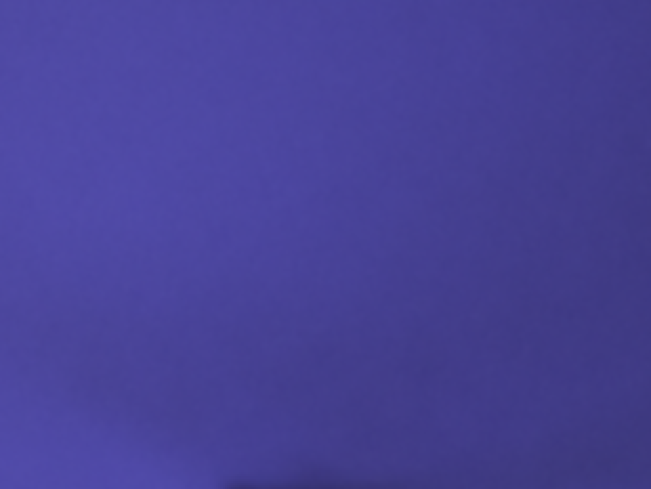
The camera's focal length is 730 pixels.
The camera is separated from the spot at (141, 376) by 10.6 centimetres.
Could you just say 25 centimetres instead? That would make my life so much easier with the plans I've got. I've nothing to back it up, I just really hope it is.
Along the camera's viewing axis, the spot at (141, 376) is 10.6 centimetres out.
